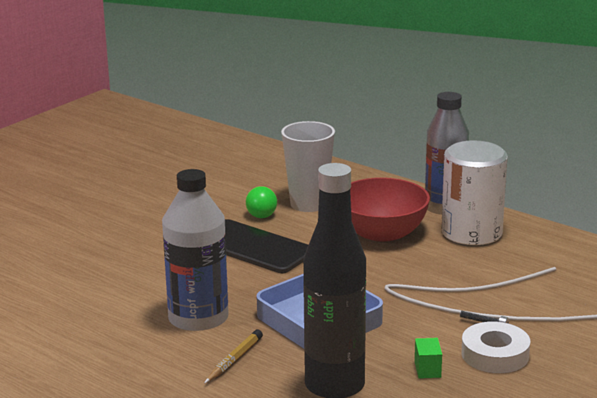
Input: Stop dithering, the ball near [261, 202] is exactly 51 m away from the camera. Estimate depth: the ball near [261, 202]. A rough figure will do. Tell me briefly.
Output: Roughly 1.6 m. The 51 m figure must have the wrong number or unit.
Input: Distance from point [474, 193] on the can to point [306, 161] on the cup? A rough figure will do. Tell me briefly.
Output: Close to 0.2 m.
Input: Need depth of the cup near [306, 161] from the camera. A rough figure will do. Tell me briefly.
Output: It's roughly 1.6 m from the lens.
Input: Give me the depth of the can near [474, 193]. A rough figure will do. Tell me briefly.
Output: The can near [474, 193] sits about 1.5 m away.
